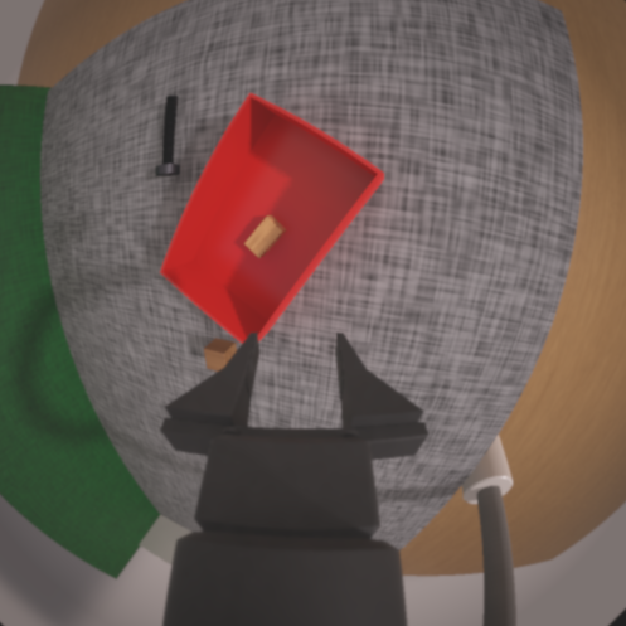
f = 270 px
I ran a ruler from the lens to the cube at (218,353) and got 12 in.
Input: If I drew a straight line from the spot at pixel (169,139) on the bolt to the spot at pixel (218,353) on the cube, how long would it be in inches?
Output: 10 in.
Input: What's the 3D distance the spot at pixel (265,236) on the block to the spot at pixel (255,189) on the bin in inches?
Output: 2 in.
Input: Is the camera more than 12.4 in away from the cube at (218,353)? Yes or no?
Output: No.
